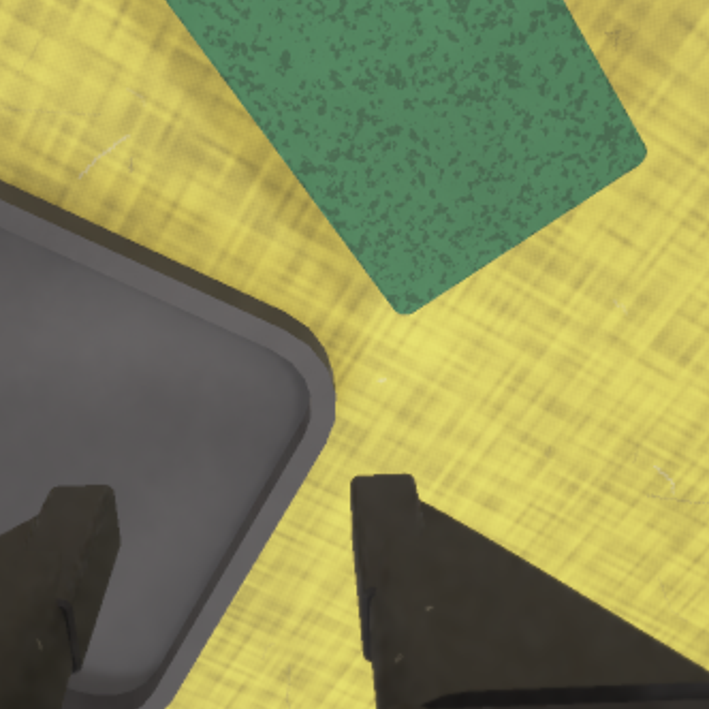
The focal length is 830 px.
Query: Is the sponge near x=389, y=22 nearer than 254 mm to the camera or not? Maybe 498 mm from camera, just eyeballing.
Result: yes
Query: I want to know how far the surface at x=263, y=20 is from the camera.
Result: Around 169 mm.
